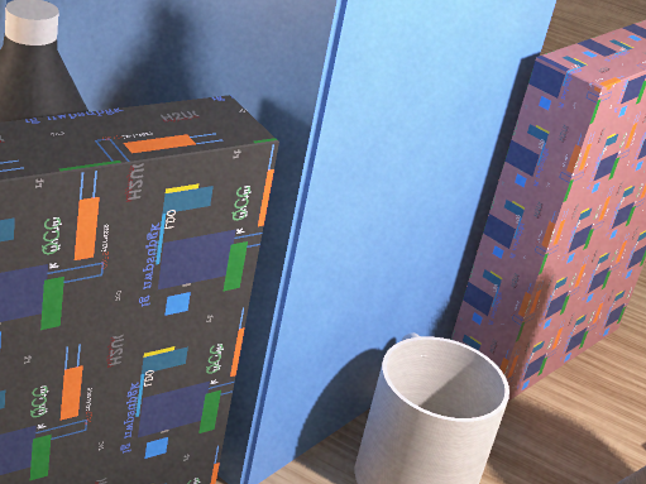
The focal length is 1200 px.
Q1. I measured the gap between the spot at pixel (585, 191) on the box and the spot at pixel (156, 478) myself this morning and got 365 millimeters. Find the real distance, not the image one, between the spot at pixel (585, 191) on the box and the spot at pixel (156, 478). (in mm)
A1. 365 millimeters

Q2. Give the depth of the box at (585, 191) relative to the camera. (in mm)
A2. 865 millimeters

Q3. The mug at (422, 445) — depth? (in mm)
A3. 796 millimeters

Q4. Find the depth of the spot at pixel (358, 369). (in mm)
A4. 876 millimeters

